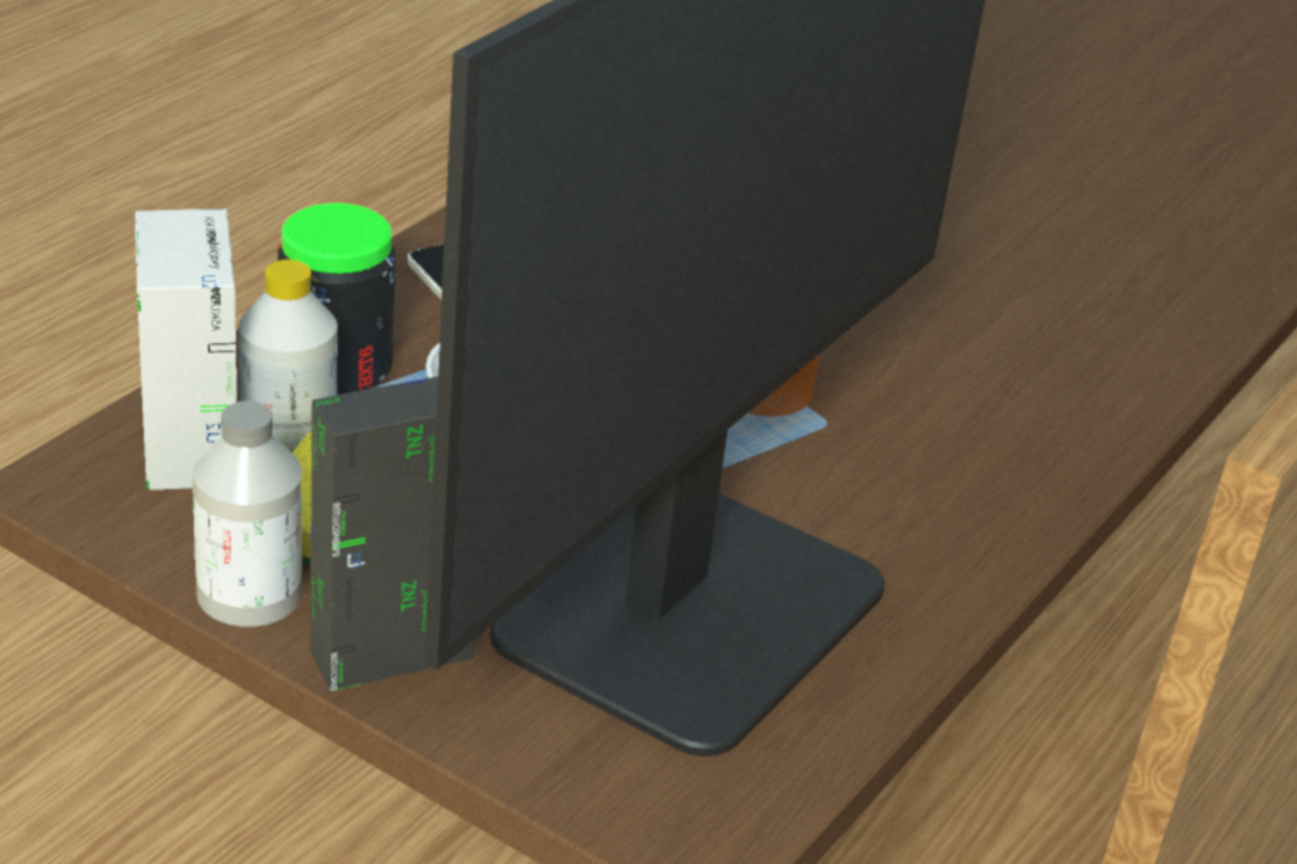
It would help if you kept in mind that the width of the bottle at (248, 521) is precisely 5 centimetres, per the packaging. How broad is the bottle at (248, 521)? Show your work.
True size ~ 5.0 cm (your figure)
No estimate is needed, so the answer is 5.0 cm.
